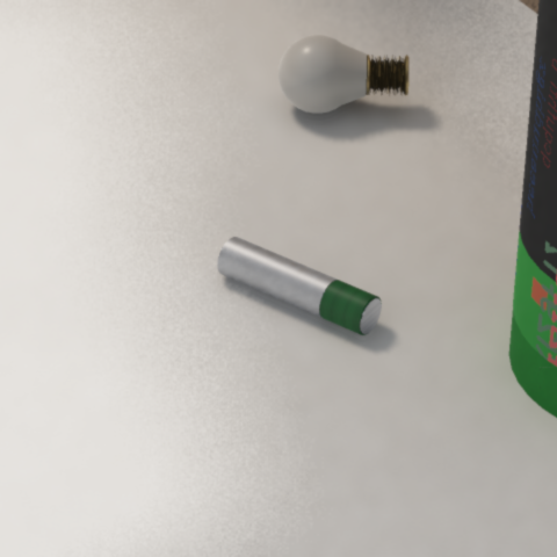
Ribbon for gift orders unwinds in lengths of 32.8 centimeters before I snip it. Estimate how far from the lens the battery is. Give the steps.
Real size ~ 4.5 cm
Endpoints: (221, 252), (378, 319)
Apparent size = sqrt((378 - 221)**2 + (319 - 252)**2) = 171 px
Focal length ~ 2350 px
Distance from the camera = focal length * real size / apparent size = 2350 * 4.5 / 171 = 61.8 cm
